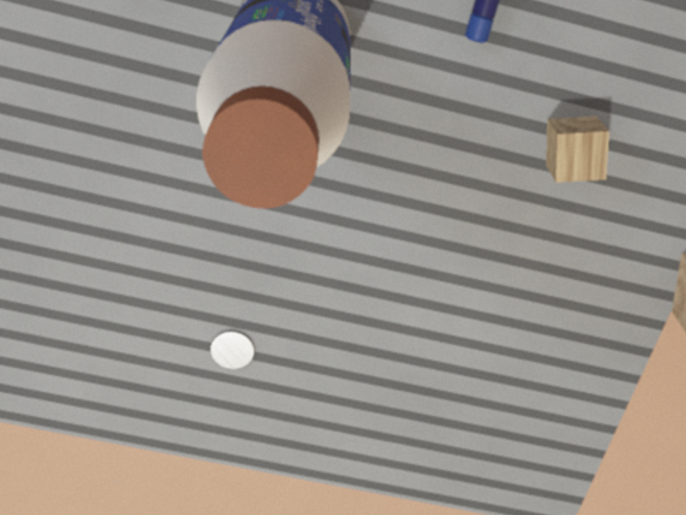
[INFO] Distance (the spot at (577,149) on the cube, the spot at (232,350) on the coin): 18.4 cm
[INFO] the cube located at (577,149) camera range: 35.9 cm
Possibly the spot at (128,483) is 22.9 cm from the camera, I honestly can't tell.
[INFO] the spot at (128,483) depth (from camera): 46.4 cm
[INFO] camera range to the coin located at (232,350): 42.5 cm
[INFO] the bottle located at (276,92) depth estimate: 23.4 cm
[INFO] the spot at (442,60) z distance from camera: 36.5 cm
